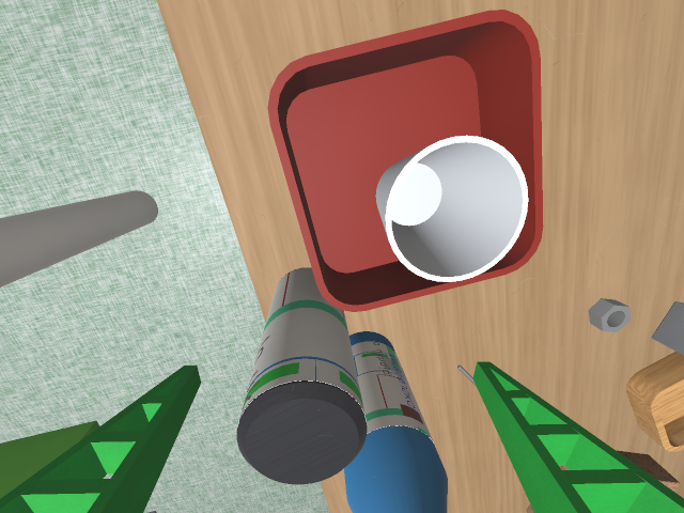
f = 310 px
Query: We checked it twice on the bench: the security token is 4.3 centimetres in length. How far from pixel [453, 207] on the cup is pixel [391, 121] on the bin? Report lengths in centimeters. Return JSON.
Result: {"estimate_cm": 7.3}
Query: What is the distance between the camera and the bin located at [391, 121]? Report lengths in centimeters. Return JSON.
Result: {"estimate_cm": 21}
